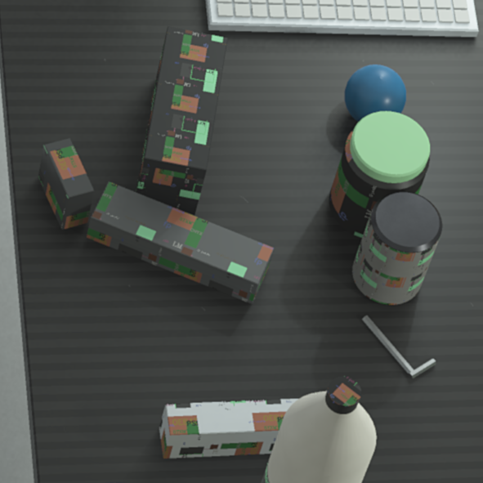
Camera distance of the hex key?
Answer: 3.02 m.
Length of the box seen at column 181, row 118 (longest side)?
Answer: 0.19 m.
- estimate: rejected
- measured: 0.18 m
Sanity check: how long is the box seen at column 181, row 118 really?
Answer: 0.18 m.
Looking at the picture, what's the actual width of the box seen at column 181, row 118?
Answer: 0.06 m.
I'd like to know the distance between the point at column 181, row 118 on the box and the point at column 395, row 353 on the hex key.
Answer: 0.31 m.
